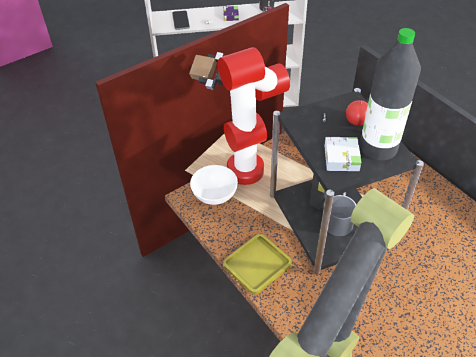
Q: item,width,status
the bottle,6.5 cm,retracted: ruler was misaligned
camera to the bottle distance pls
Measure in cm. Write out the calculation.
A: Actual span ≈ 8.4 cm
Edge pixels: (371, 88), (412, 99)
Apparent span = √((412 - 371)² + (99 - 88)²) = 42 px
Focal length ≈ 550 px
Distance = focal length · actual span / apparent span = 550 · 8.4 / 42 = 110.0 cm
